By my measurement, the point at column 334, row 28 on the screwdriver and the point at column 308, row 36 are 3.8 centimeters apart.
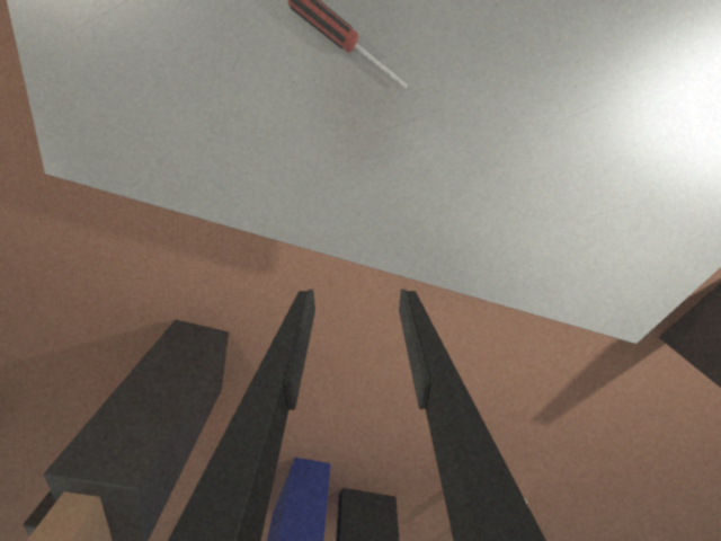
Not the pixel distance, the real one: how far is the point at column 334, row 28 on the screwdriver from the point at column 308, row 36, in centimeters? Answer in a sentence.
The straight-line distance between the point at column 334, row 28 on the screwdriver and the point at column 308, row 36 is 3.8 centimeters.
